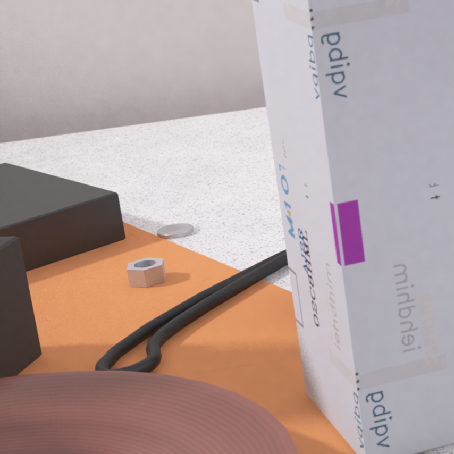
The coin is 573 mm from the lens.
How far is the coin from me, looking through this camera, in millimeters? 573 mm
